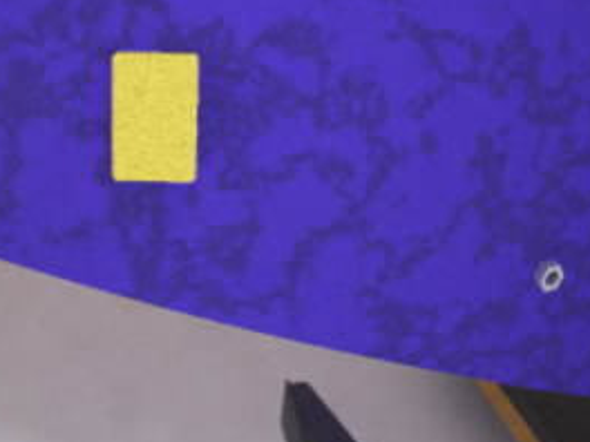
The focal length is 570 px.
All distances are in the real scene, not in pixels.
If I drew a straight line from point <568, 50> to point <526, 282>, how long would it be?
Approximately 22.3 cm.

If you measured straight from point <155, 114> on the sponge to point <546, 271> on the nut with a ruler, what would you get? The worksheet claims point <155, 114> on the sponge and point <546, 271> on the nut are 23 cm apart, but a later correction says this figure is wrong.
They're about 39.6 cm apart.

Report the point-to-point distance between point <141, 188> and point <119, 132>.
I'd say 6 cm.

